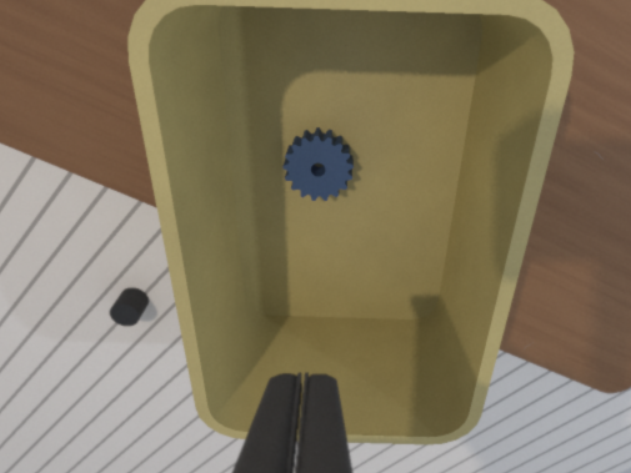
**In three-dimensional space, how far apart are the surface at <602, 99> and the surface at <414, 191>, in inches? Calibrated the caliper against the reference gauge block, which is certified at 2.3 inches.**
3.7

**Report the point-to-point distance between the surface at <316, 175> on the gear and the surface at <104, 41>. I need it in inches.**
4.2

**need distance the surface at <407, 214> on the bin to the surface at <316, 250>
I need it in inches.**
2

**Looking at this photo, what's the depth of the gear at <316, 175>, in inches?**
8.5

